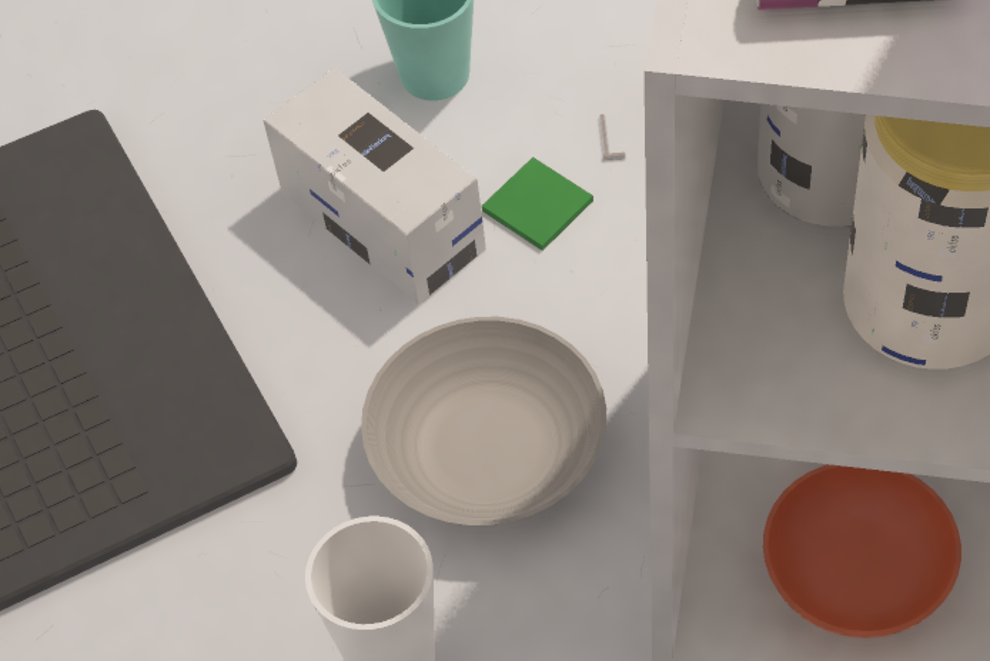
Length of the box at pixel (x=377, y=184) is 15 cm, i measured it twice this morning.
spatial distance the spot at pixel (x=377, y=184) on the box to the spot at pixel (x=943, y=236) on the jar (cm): 48.9
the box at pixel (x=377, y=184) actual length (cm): 15
